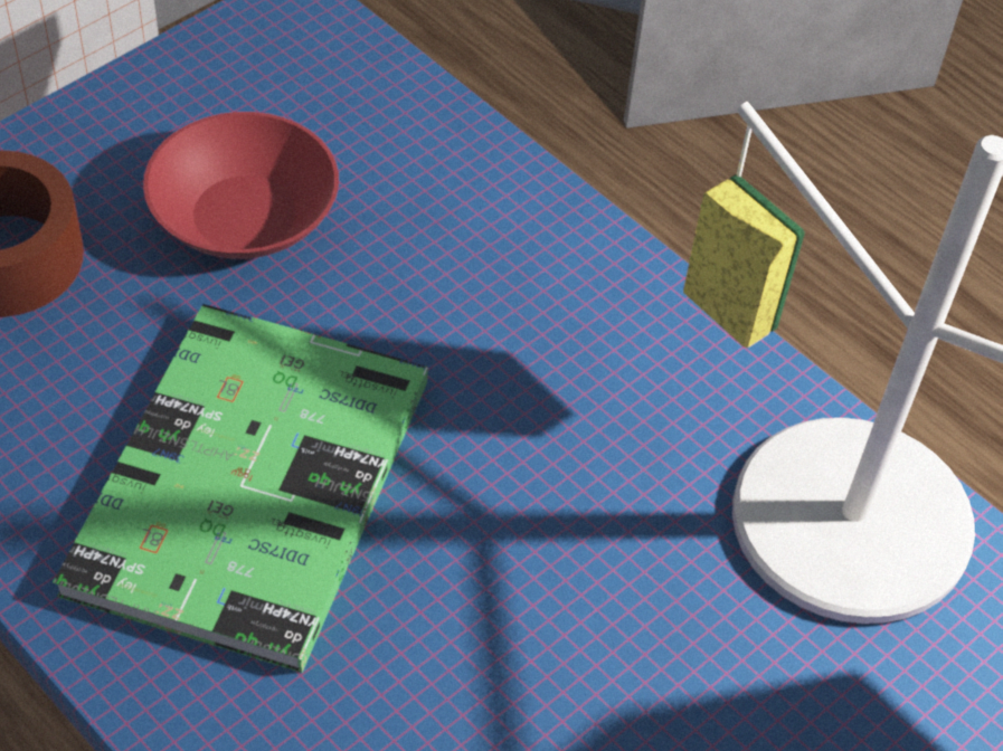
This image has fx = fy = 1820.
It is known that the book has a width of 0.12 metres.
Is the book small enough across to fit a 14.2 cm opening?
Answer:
yes
